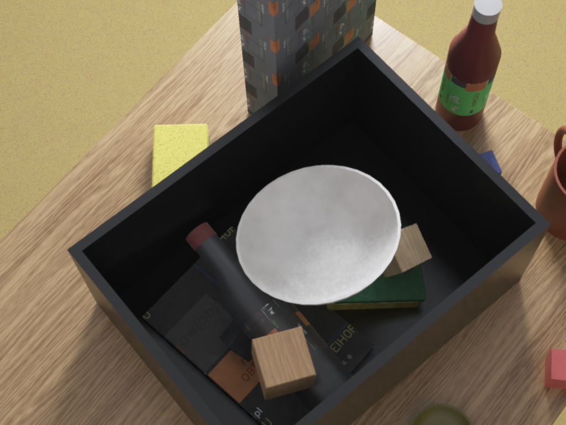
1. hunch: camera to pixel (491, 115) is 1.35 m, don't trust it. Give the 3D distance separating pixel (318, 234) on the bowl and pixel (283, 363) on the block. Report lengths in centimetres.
~18.2 cm
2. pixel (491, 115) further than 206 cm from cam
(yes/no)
no
